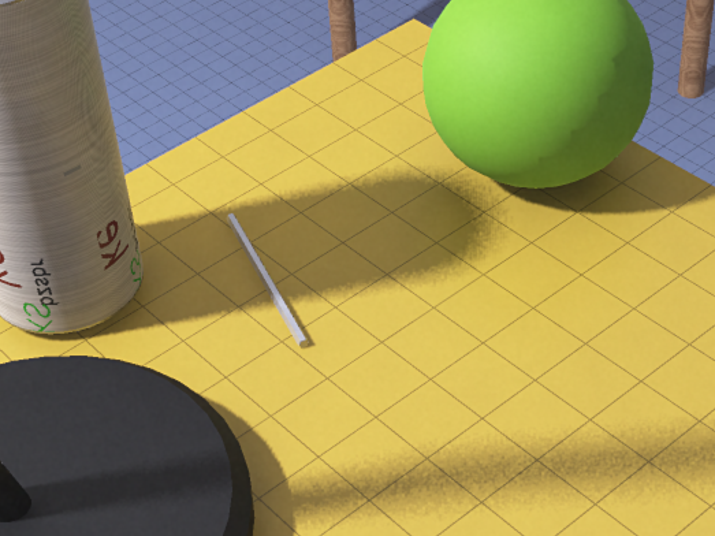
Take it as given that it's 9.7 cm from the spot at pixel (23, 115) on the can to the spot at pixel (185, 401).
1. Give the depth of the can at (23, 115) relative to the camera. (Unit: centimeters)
About 44.1 centimeters.
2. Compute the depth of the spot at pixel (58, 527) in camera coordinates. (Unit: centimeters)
About 42.1 centimeters.
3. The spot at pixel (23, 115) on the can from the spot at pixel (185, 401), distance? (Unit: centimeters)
9.7 centimeters.
